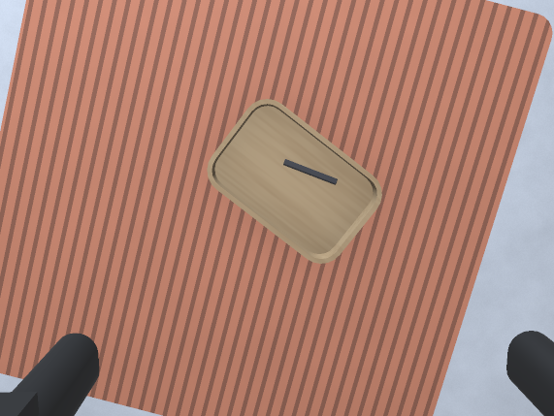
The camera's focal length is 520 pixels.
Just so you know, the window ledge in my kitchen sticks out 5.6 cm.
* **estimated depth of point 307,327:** 41 cm.
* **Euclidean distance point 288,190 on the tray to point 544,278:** 21 cm.
